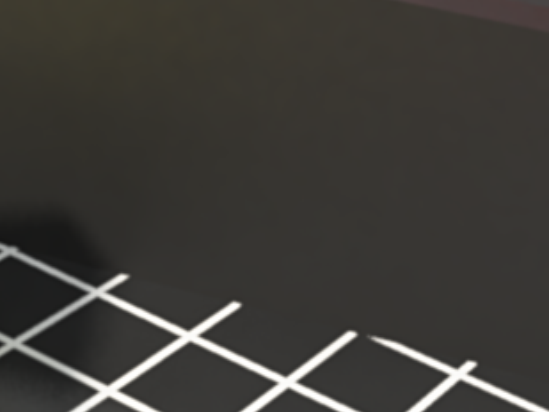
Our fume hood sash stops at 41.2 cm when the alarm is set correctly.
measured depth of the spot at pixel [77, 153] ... 37.8 cm
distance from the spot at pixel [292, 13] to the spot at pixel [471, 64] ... 3.6 cm
